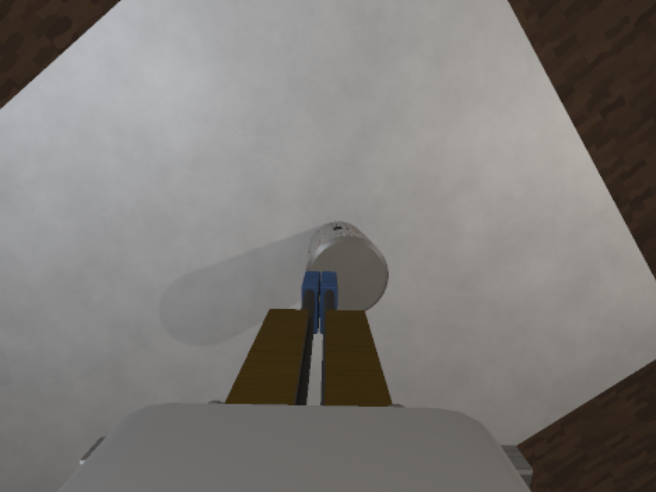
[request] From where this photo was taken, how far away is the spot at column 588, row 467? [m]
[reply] 1.654
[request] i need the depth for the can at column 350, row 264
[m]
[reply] 0.234
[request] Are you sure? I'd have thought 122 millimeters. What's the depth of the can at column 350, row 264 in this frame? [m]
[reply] 0.234
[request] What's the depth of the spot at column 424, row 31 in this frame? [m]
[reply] 0.295
